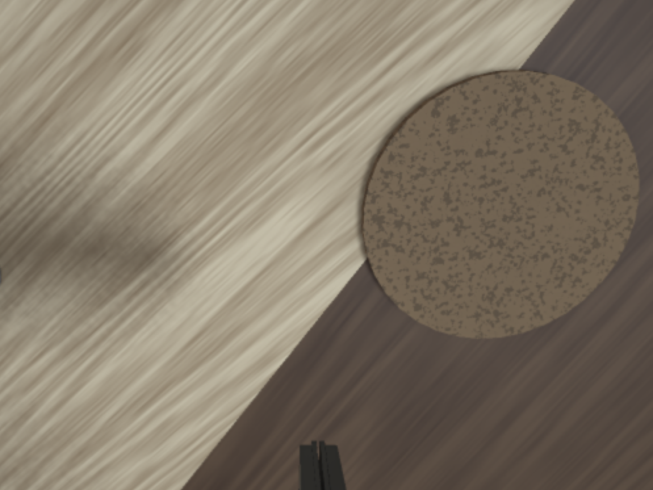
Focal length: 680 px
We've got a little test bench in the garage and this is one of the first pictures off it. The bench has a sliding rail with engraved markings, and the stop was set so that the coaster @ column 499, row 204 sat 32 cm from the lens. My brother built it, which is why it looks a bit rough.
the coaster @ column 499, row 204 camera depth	32 cm
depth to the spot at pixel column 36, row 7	27 cm
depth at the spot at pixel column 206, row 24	28 cm
